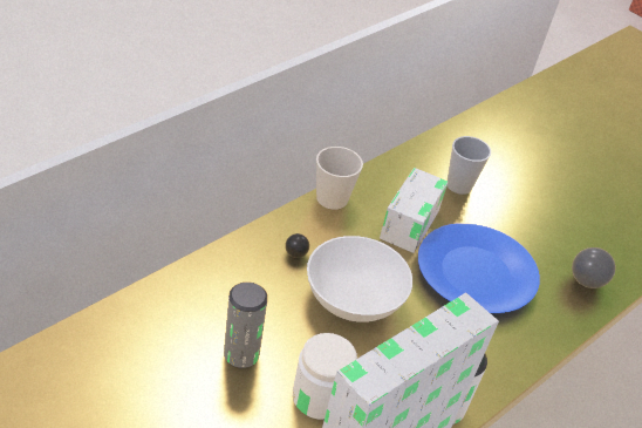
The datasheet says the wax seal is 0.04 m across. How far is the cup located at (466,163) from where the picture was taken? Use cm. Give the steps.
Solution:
Actual size ≈ 6.1 cm
Edges: (449, 157), (481, 172)
Size in pixels = √((481 - 449)² + (172 - 157)²) = 35 px
Focal length ≈ 870 px
Depth = focal length · actual size / size in pixels = 870 · 6.1 / 35 = 151.6 cm
